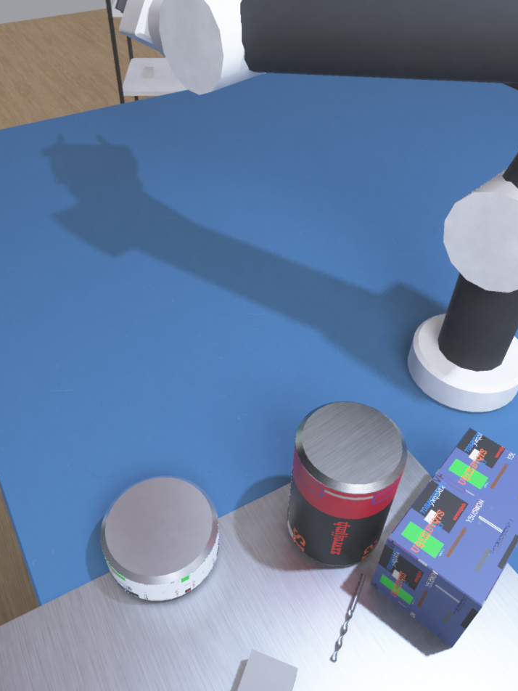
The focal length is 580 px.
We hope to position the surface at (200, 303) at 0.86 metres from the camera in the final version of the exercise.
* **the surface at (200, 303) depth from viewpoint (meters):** 0.651
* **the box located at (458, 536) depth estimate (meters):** 0.383
